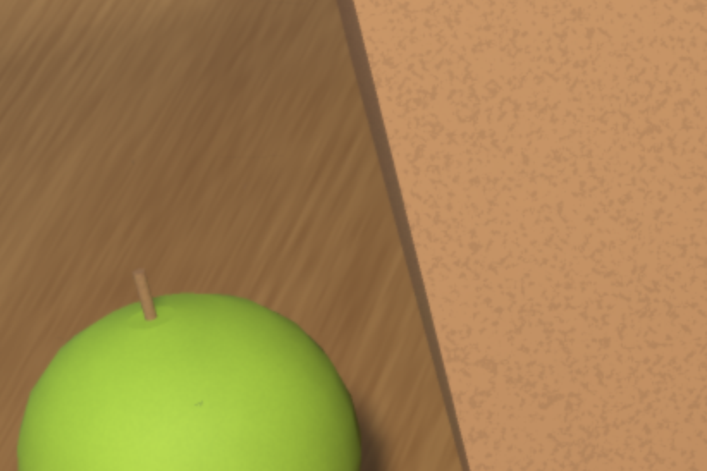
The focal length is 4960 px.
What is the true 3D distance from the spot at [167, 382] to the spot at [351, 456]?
4.3 cm
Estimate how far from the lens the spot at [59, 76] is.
129.1 cm
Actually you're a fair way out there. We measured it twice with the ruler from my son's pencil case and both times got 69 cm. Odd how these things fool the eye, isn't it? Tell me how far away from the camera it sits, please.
69 cm
